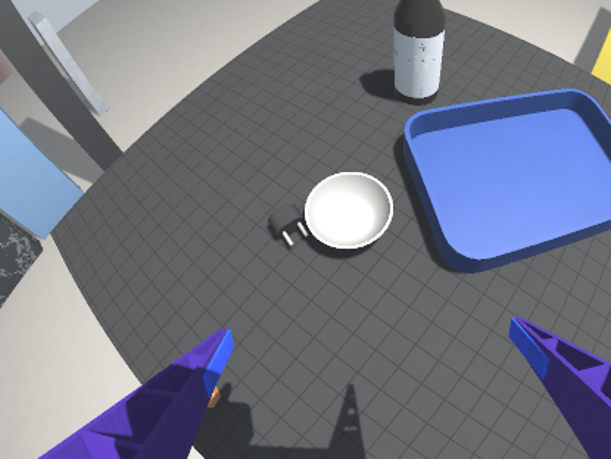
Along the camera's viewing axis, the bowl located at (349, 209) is 41 centimeters out.
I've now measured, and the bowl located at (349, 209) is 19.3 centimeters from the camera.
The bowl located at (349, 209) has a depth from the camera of 19.3 centimeters.
